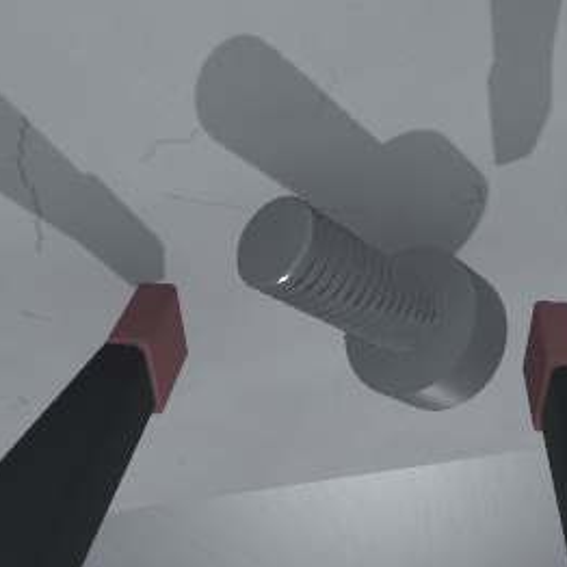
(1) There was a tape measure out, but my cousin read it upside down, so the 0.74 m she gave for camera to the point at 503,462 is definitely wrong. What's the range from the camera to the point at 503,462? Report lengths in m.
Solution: 0.27
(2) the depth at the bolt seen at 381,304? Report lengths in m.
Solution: 0.112
